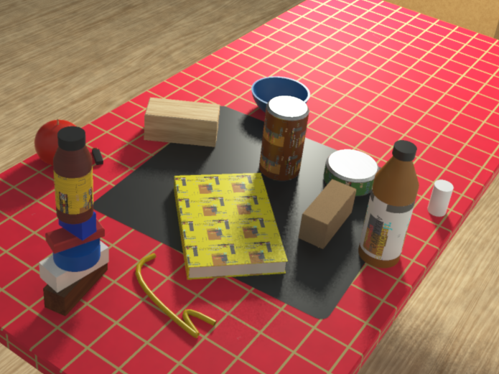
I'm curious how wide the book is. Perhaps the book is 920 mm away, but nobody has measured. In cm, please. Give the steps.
Depth ≈ 104.9 cm
Opposite edges: (180, 228), (275, 221)
Apparent size = √((275 - 180)² + (228 - 221)²) = 95 px
Focal length ≈ 750 px
Physical size = depth · apparent size / focal length = 104.9 · 95 / 750 = 13.3 cm
